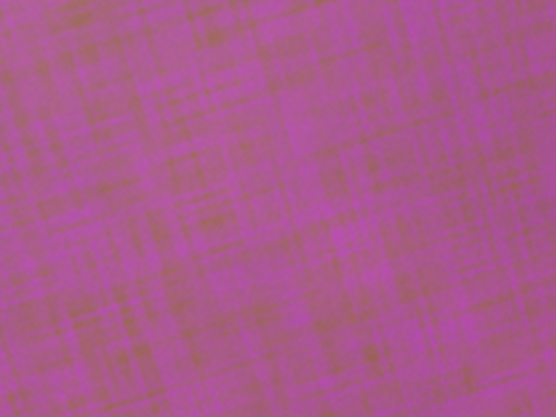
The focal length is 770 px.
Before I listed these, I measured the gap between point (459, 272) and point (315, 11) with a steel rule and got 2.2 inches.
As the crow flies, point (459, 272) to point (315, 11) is 2.2 inches.
